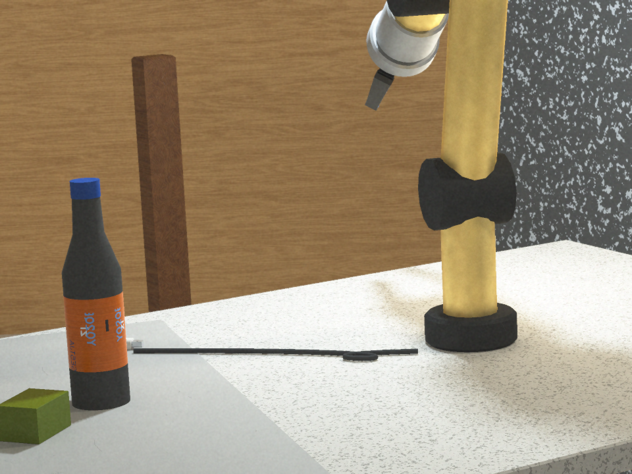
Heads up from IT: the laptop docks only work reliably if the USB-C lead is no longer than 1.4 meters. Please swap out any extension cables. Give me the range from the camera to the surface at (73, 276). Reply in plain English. Estimated at 1.7 meters.
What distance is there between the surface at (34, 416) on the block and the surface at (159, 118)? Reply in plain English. Around 1.5 meters.
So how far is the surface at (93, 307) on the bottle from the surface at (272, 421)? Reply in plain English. That's roughly 0.2 meters.
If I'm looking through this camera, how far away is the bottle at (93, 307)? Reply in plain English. The bottle at (93, 307) sits about 1.7 meters away.
